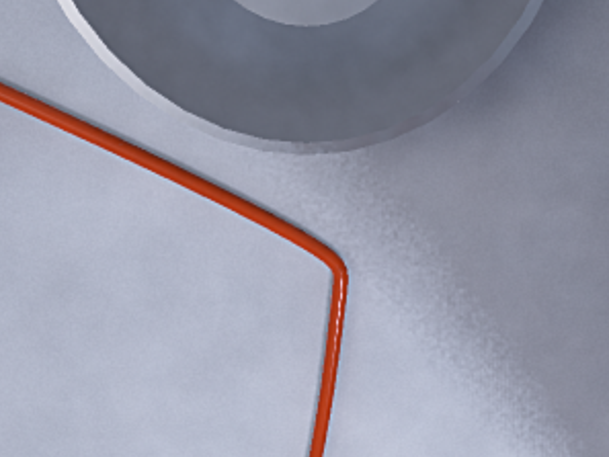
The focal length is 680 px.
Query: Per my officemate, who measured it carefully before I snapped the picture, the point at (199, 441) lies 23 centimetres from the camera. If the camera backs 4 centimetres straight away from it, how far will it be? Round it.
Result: 27 centimetres.
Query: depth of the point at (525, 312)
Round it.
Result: Approx. 21 centimetres.
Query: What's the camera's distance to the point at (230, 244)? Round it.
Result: Approx. 21 centimetres.
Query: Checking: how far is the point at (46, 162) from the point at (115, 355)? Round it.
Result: Approx. 6 centimetres.
